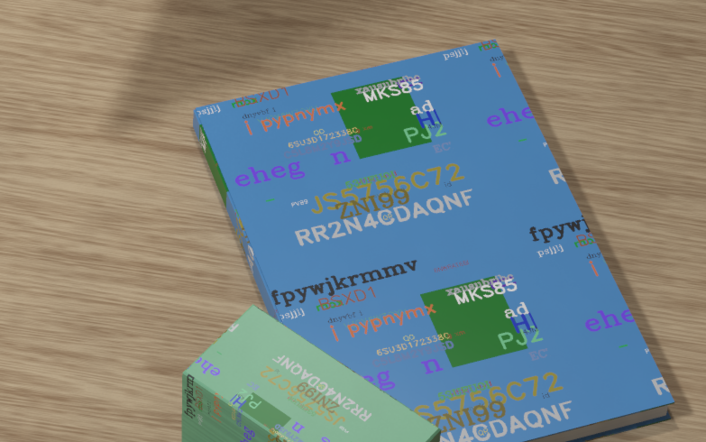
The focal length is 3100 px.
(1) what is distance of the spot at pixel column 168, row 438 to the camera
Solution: 1.3 m
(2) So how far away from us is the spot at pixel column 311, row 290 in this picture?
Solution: 1.34 m
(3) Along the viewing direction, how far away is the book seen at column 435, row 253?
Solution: 1.35 m
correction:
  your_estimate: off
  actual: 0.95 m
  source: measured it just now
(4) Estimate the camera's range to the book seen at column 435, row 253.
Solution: 0.95 m
